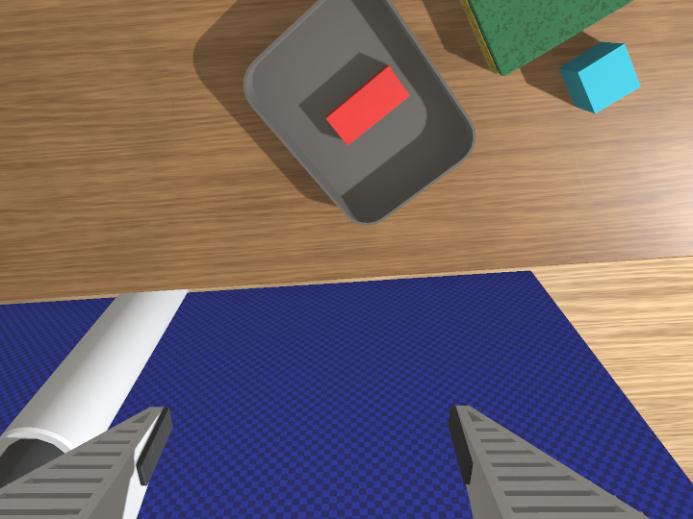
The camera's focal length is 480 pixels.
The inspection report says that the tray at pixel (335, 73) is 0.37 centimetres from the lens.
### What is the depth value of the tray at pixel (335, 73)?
Roughly 35 centimetres. The 0.37 centimetres figure must have the wrong number or unit.

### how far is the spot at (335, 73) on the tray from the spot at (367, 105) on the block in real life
approximately 3.4 centimetres

